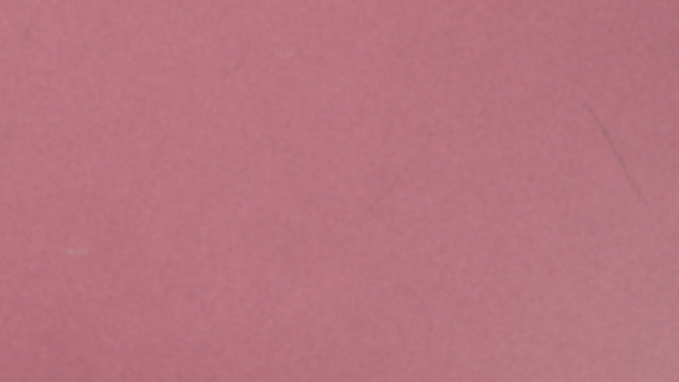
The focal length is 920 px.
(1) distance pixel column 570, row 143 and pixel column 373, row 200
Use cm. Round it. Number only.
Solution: 4
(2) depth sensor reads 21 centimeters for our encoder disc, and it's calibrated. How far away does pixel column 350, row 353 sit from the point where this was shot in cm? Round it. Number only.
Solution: 15
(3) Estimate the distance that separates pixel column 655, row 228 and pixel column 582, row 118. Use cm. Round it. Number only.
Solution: 2
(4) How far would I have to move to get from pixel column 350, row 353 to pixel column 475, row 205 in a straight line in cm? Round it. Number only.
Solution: 3
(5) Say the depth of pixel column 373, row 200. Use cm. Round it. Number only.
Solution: 15
